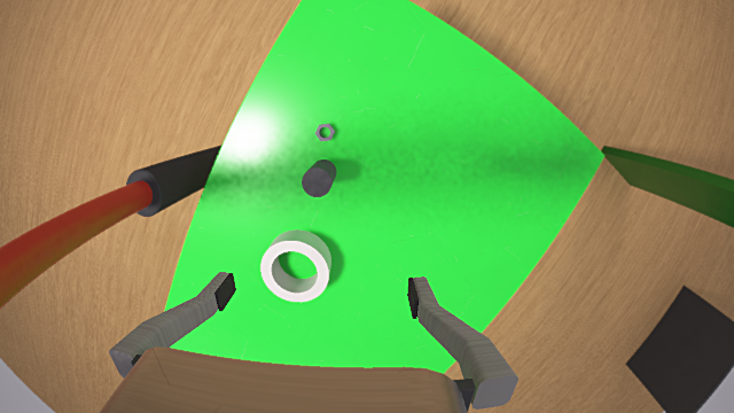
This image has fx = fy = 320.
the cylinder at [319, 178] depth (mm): 421
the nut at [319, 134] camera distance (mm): 470
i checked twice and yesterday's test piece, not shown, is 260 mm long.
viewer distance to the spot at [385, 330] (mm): 587
